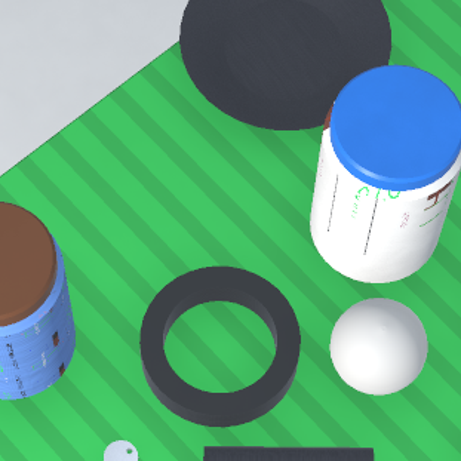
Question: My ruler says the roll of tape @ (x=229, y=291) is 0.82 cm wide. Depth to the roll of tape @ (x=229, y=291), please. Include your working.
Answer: 0.82 cm can't be right, so I'll go by the picture.
Physical span ~ 10.6 cm
Edge pixels: (140, 346), (300, 346)
Span in pixels = 300 - 140 = 160 px
Focal length ~ 1690 px
Distance from the camera = focal length * physical span / span in pixels = 1690 * 10.6 / 160 = 112.0 cm
